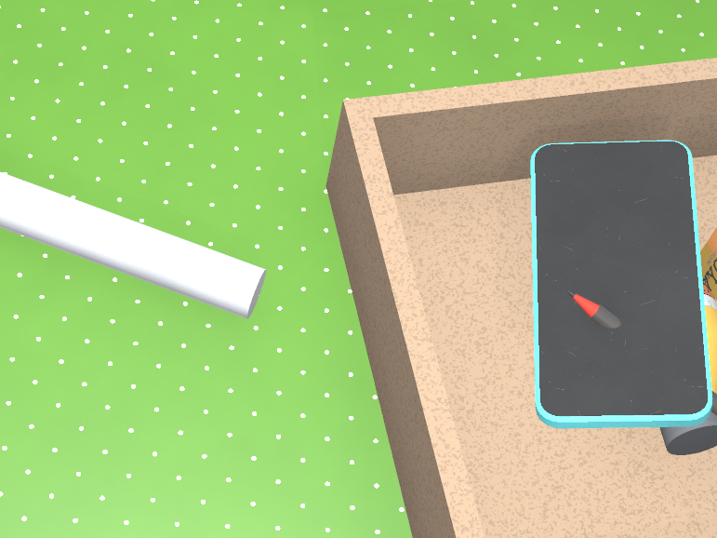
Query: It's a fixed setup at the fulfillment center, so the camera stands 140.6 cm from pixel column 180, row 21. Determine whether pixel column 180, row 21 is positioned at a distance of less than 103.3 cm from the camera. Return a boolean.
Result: false
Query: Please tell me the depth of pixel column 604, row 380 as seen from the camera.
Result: 118.3 cm
